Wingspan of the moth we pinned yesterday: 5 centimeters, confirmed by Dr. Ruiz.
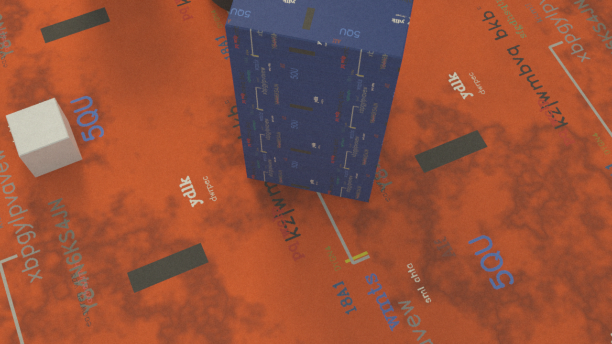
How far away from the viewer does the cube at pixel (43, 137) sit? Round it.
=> 50 centimeters.
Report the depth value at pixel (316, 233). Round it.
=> 51 centimeters.
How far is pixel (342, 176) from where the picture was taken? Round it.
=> 49 centimeters.
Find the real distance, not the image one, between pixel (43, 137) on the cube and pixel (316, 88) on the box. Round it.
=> 22 centimeters.
